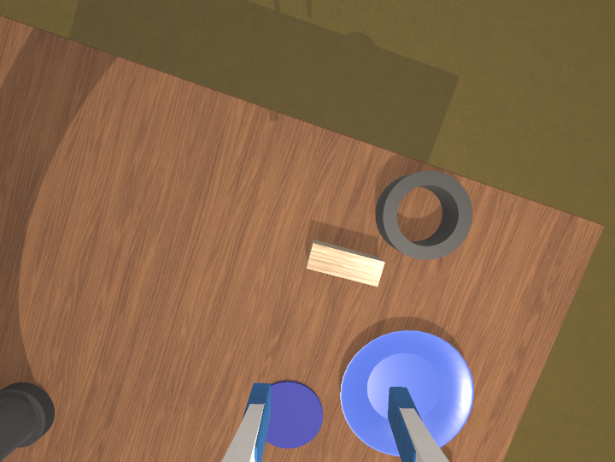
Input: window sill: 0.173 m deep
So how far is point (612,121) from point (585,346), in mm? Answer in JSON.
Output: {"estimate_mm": 789}
